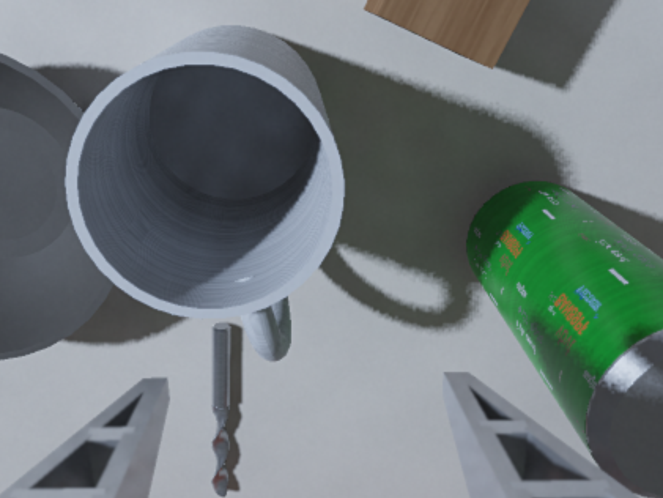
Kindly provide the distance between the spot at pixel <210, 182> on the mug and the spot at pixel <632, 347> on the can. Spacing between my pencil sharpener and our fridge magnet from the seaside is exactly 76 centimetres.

They're about 17.1 centimetres apart.

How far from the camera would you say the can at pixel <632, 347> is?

Close to 17.8 centimetres.

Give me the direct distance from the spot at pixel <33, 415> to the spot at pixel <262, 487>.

Just about 11.5 centimetres.

